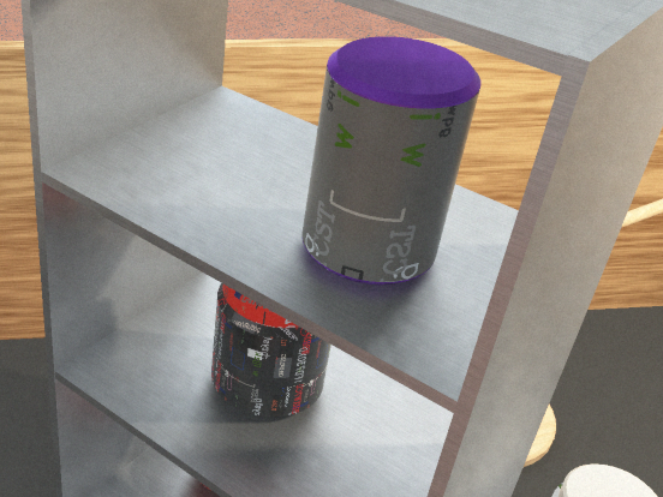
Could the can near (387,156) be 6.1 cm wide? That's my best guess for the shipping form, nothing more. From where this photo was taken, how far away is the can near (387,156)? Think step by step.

Physical span ~ 7.1 cm
Opposite edges: (315, 149), (458, 171)
Span in the image = sqrt((458 - 315)**2 + (171 - 149)**2) = 145 px
Focal length ~ 890 px
Depth = focal length * physical span / span in the image = 890 * 7.1 / 145 = 43.6 cm
